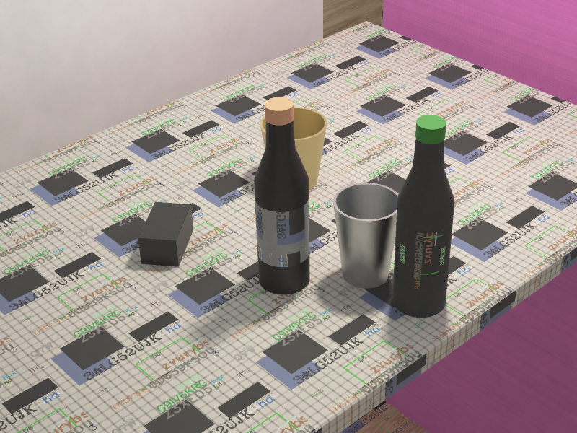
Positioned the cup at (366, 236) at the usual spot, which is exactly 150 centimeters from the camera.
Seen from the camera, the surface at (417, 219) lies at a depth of 141.3 centimeters.
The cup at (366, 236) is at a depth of 150 centimeters.
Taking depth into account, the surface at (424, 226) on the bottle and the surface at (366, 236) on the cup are 11.5 centimeters apart.
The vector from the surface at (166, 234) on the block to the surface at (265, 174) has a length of 24.1 centimeters.
